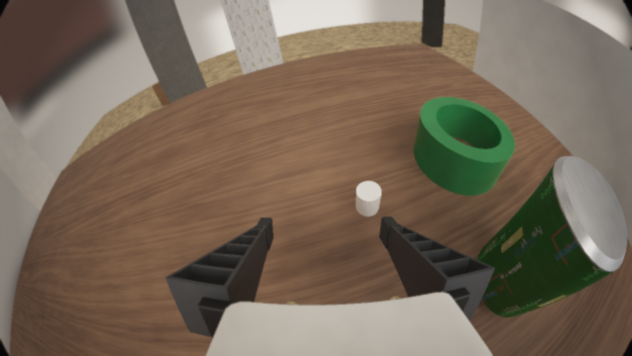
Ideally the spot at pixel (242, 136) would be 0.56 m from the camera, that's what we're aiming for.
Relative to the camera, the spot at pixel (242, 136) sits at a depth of 0.298 m.
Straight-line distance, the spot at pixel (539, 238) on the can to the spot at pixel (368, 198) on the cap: 0.129 m.
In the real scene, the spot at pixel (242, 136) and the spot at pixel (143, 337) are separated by 0.28 m, point to point.
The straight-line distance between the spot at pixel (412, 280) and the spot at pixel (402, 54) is 0.517 m.
